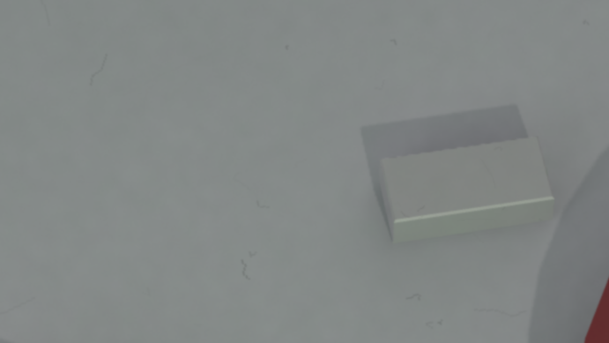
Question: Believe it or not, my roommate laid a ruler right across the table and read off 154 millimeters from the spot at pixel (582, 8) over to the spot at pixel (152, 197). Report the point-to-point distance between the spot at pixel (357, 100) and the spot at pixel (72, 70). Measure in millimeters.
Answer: 91

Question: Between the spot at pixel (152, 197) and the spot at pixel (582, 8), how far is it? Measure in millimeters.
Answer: 154

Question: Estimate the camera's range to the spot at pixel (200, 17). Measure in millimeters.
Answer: 1023

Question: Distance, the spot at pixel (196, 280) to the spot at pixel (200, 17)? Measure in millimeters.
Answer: 100

